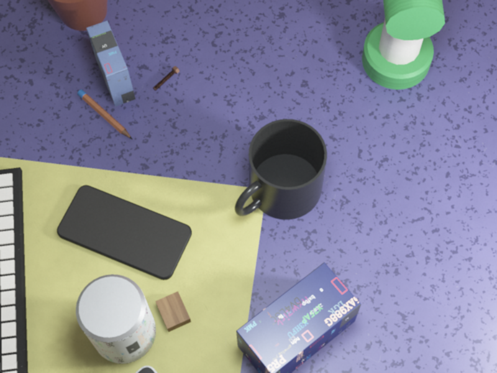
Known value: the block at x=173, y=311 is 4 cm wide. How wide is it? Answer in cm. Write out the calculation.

Physical span ≈ 4.0 cm, as given
Answer: 4.0 cm
